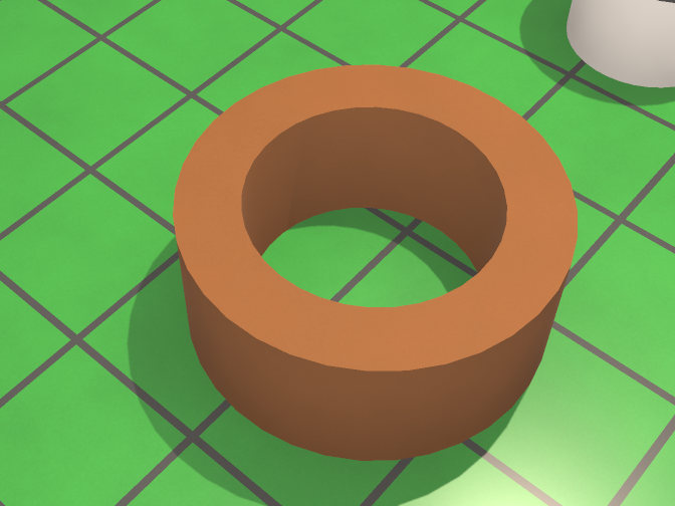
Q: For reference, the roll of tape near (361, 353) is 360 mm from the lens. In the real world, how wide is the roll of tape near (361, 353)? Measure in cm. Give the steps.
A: Distance = 36.0 cm (your figure)
Endpoints: (174, 200), (553, 317)
Size in pixels = √((553 − 174)² + (317 − 200)²) = 397 px
Focal length ≈ 1070 px
Actual size = distance × size in pixels / focal length = 36.0 × 397 / 1070 = 13.4 cm
